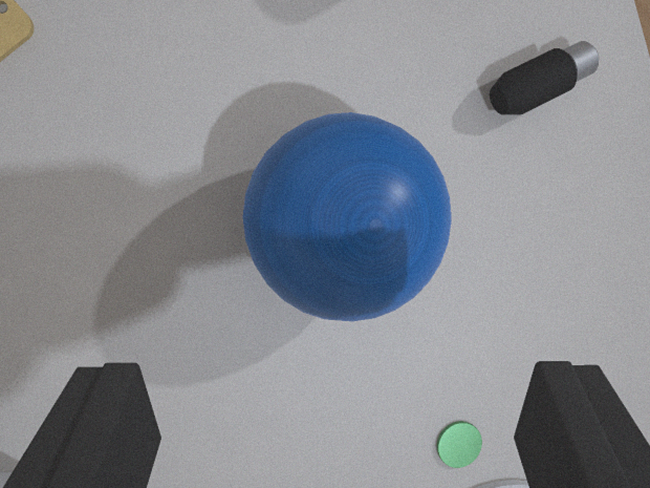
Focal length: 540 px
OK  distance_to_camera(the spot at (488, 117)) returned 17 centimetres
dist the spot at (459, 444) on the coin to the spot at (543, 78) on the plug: 12 centimetres
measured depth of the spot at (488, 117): 17 centimetres
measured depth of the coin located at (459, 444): 18 centimetres
